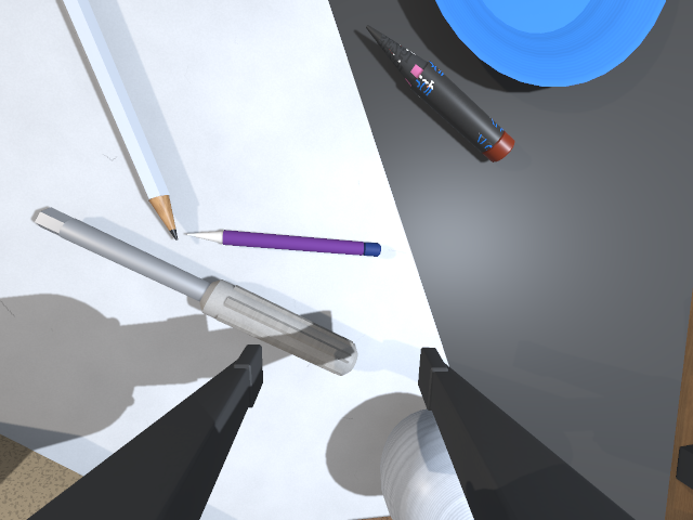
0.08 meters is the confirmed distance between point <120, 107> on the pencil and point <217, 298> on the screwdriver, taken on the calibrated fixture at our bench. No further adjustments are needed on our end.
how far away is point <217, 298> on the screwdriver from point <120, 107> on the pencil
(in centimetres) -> 8
